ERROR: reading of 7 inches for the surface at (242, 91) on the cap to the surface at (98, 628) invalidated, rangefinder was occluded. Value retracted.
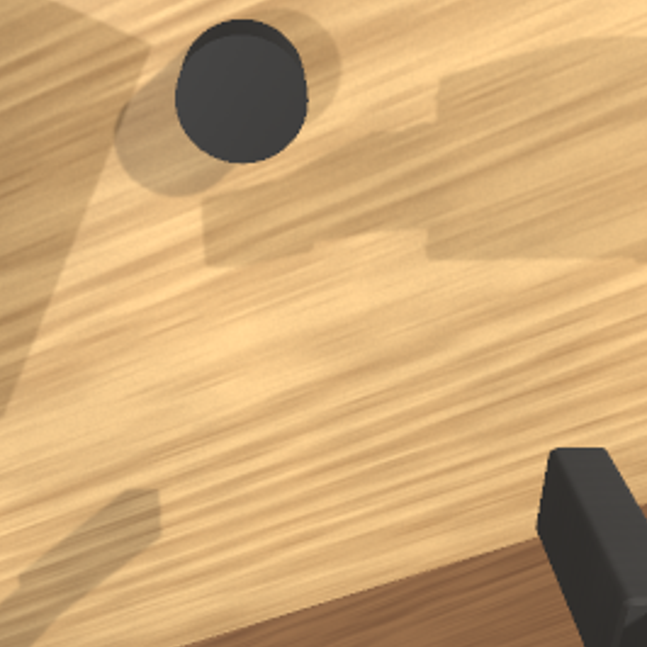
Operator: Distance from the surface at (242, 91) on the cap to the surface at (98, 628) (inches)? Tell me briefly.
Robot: About 5.8 inches.
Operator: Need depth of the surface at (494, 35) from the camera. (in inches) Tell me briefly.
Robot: The surface at (494, 35) sits about 5.5 inches away.
